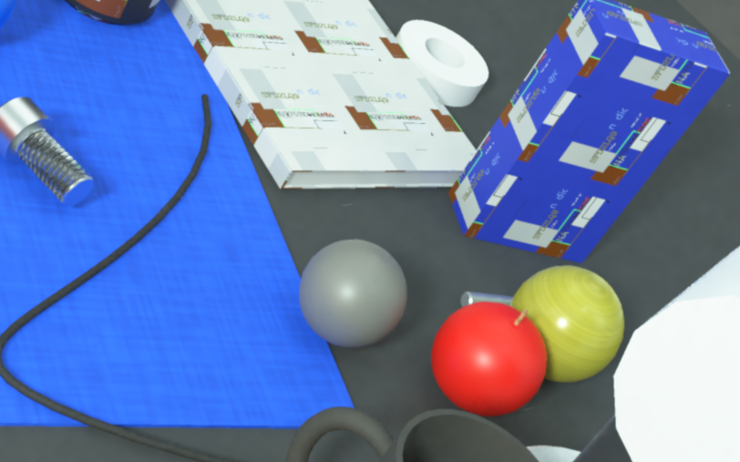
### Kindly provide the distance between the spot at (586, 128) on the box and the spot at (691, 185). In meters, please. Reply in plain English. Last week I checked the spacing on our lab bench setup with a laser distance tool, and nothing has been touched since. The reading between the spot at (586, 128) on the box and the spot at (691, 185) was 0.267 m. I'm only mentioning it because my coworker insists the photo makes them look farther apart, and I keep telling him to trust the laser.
From the spot at (586, 128) on the box to the spot at (691, 185) it is 0.267 meters.

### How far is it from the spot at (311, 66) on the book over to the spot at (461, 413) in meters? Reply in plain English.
Between the spot at (311, 66) on the book and the spot at (461, 413), the distance is 0.367 meters.

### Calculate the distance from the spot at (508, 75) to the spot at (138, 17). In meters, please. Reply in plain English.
Straight-line distance, the spot at (508, 75) to the spot at (138, 17): 0.316 meters.

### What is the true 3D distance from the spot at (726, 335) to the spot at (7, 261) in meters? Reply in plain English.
The 3D distance between the spot at (726, 335) and the spot at (7, 261) comes to 0.344 meters.

